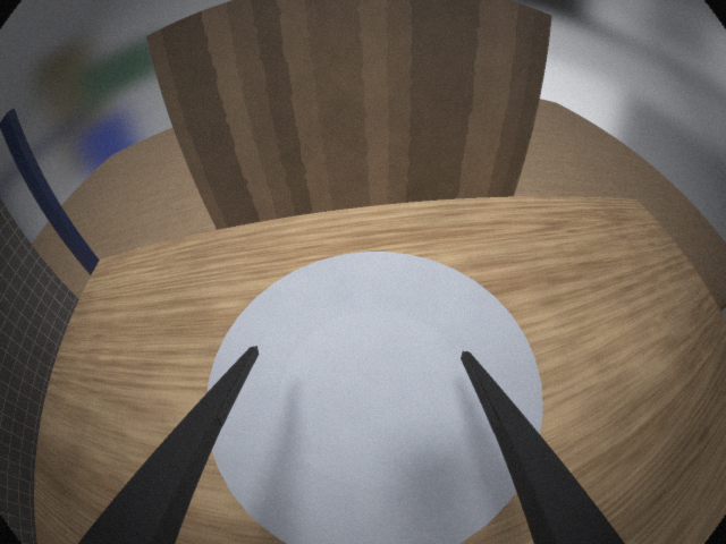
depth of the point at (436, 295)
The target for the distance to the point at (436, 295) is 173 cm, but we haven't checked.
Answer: 16.8 cm from the camera.
